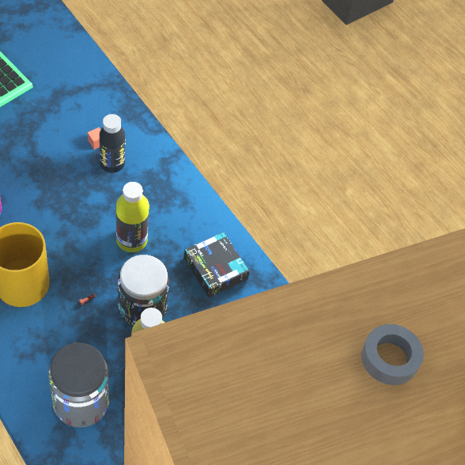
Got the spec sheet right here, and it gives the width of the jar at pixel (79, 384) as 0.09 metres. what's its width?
0.09 metres
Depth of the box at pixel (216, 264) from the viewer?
1.76 metres
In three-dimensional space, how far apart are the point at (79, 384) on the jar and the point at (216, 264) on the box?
0.37 metres
